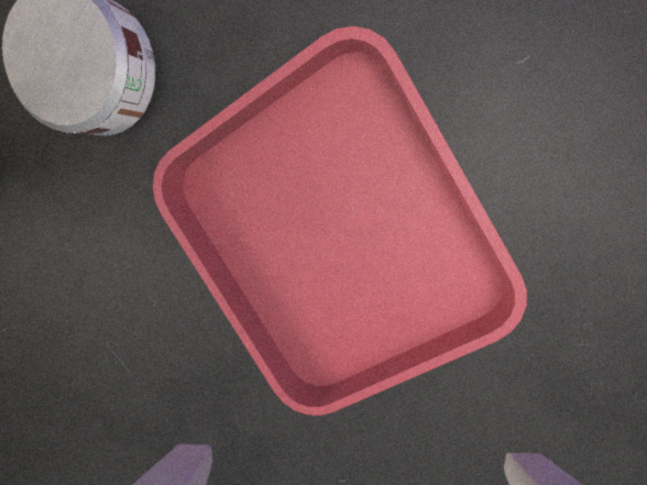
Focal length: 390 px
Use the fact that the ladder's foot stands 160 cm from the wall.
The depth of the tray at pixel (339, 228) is 24.9 cm.
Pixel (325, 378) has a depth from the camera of 27.2 cm.
